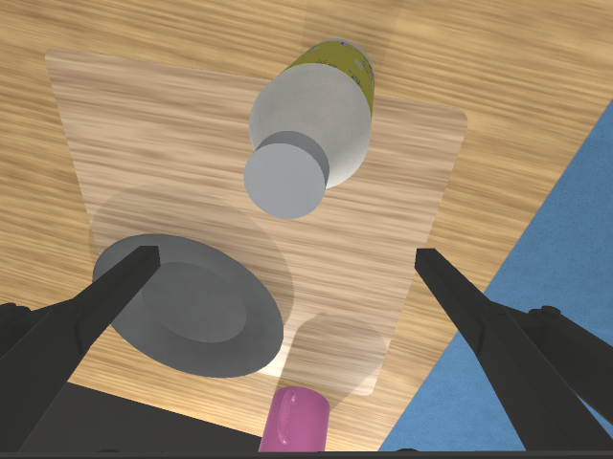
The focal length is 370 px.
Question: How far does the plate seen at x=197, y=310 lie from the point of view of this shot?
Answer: approx. 43.4 centimeters

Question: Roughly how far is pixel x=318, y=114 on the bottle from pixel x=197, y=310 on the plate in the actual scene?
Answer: approx. 34.8 centimeters

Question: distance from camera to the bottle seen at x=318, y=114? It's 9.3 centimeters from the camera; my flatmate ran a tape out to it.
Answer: 9.3 centimeters

